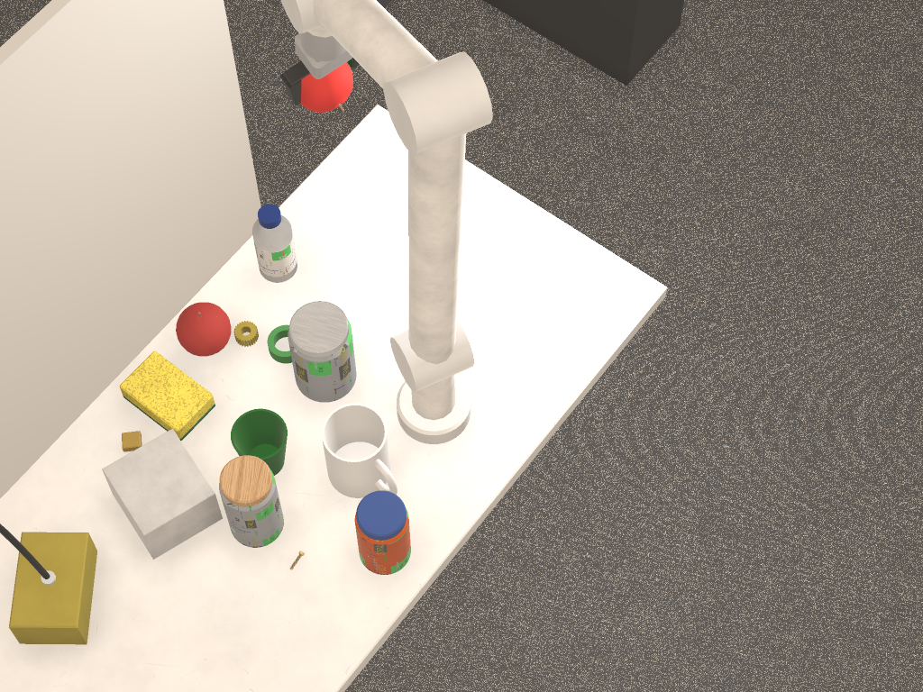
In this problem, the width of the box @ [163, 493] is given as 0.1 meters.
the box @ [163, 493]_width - 0.1 meters
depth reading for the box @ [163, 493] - 2.12 meters
